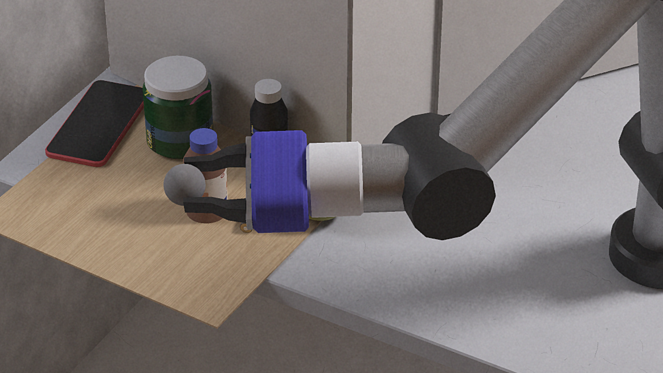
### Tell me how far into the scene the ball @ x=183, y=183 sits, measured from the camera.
1.73 m

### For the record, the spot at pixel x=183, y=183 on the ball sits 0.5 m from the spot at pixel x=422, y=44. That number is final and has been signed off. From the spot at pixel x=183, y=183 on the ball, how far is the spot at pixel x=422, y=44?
0.5 m

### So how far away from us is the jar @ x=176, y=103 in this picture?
2.09 m

